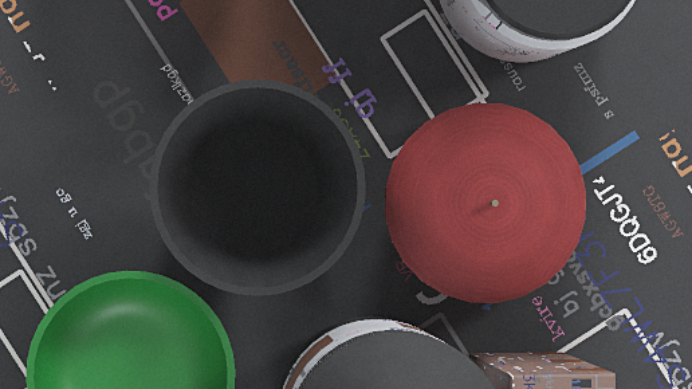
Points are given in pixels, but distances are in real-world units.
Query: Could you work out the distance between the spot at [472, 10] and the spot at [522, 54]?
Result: 0.05 meters
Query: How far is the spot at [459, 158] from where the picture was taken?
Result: 1.38 meters
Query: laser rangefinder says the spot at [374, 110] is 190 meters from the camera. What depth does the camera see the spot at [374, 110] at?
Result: Roughly 1.45 meters. The 190 meters figure must have the wrong number or unit.
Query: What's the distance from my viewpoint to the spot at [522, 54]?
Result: 1.38 meters
